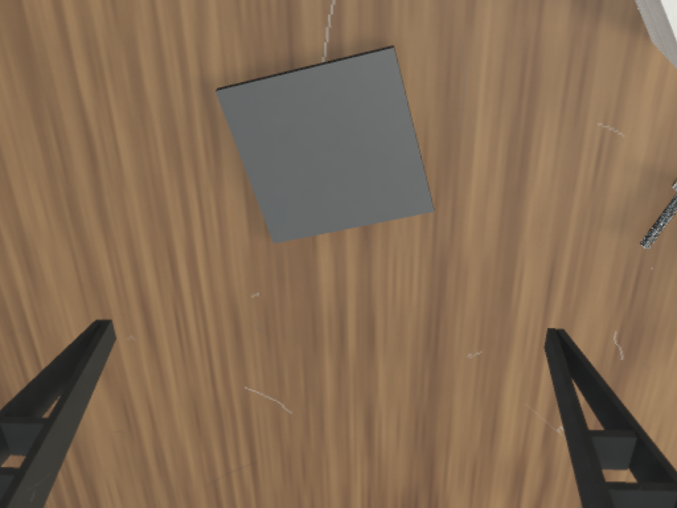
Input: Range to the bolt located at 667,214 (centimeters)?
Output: 18.8 cm
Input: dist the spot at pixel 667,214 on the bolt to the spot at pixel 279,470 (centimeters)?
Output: 15.4 cm
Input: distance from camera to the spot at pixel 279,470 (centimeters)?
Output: 26 cm
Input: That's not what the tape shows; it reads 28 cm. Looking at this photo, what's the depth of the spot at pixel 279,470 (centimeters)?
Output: 28 cm
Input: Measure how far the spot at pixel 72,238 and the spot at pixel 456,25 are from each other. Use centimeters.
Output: 13.3 cm
